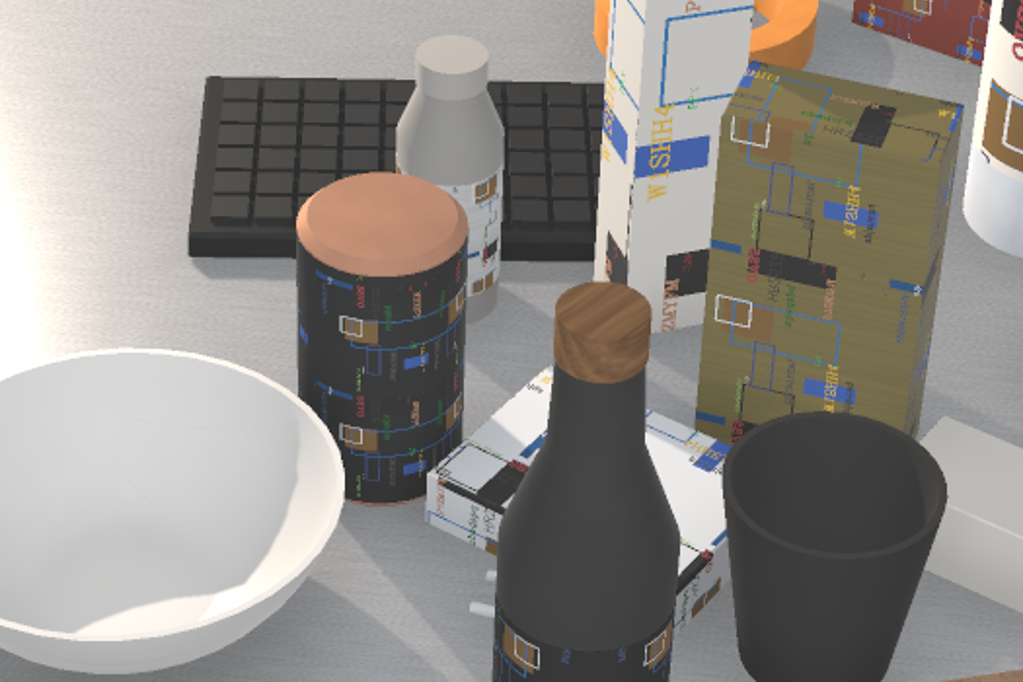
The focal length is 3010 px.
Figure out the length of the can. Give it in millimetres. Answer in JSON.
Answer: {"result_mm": 133}
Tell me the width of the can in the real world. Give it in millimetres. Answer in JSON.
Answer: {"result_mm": 64}
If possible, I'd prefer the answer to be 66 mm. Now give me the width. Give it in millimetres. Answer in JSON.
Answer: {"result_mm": 64}
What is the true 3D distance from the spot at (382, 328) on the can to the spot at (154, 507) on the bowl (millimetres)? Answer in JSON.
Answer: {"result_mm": 124}
